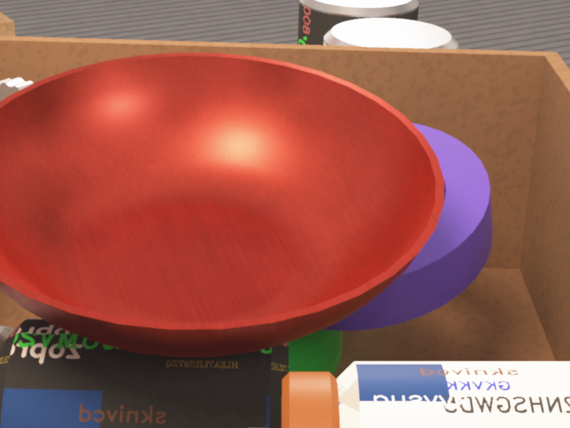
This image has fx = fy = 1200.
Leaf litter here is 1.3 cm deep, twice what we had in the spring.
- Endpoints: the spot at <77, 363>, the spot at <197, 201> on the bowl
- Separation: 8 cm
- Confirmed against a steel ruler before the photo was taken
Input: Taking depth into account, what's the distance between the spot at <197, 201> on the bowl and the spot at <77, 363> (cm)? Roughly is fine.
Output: 8
